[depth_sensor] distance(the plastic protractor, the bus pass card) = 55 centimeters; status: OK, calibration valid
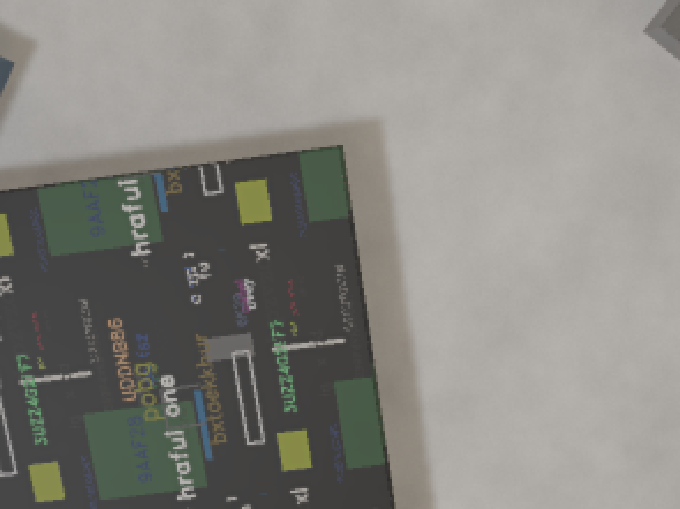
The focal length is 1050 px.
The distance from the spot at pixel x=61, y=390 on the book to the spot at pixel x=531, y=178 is 20.6 centimeters.
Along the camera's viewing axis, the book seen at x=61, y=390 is 42.5 centimeters out.
